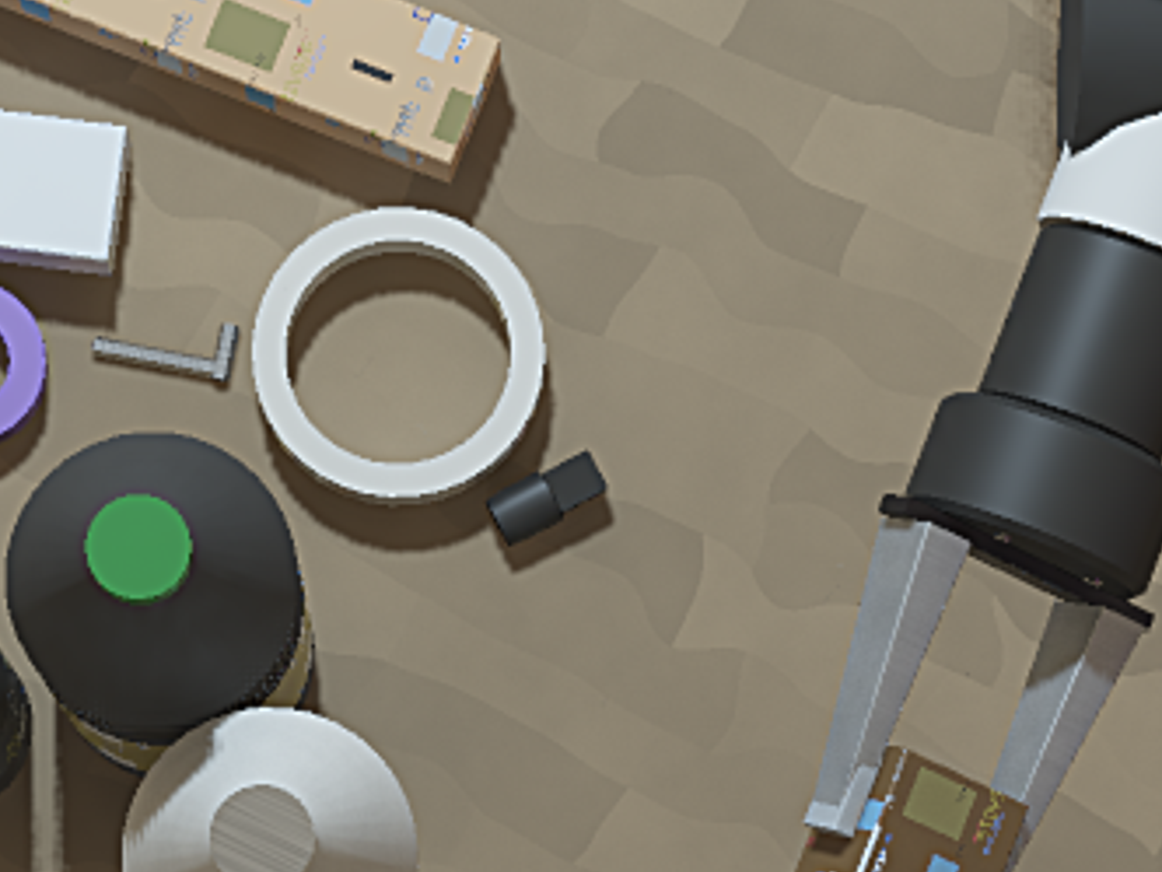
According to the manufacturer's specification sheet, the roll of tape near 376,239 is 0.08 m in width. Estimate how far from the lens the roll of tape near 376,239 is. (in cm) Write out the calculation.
Real span ≈ 8.0 cm, as given
Edges: (253, 355), (540, 355)
Span in the image = 540 - 253 = 287 px
Focal length ≈ 6240 px
Depth = focal length · real span / span in the image = 6240 · 8.0 / 287 = 173.9 cm
